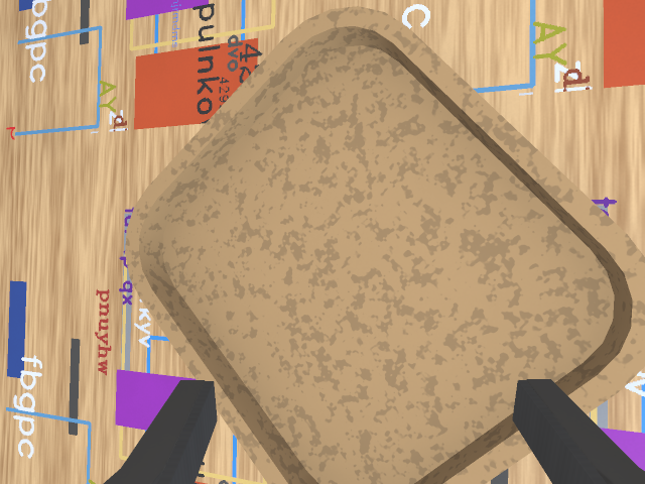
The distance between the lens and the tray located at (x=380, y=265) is 16 cm.
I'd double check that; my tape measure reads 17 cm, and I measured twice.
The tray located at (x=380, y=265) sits 17 cm from the camera.
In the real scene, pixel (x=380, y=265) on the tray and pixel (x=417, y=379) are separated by 5 cm, point to point.
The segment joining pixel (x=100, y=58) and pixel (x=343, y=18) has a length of 14 cm.
